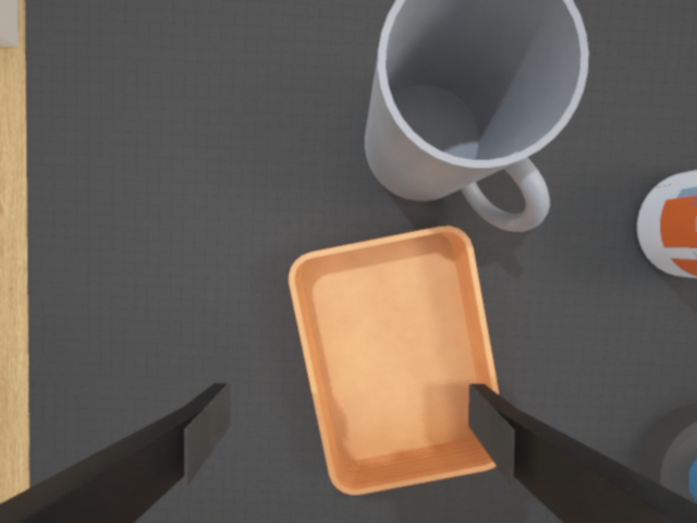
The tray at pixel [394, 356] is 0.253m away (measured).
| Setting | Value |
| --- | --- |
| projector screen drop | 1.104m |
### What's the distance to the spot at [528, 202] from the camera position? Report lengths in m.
0.16m

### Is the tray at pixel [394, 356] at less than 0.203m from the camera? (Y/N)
N

